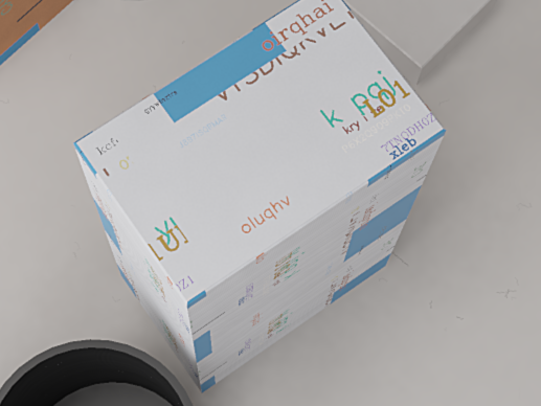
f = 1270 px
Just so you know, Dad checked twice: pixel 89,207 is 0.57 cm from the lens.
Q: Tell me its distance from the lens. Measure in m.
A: About 0.567 metres, going by the photo. Is 0.57 cm a typo?
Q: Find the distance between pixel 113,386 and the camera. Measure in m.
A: About 0.54 metres
